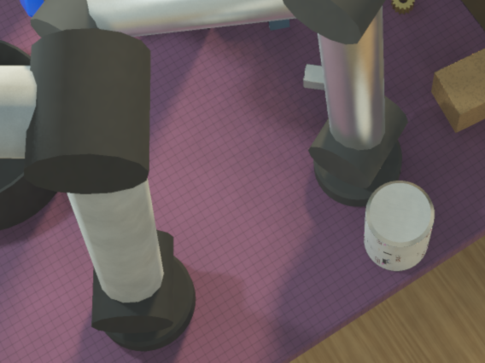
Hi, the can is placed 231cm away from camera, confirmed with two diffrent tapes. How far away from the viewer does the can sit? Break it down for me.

Depth ≈ 231.0 cm, as given
So the depth is 231.0 cm.
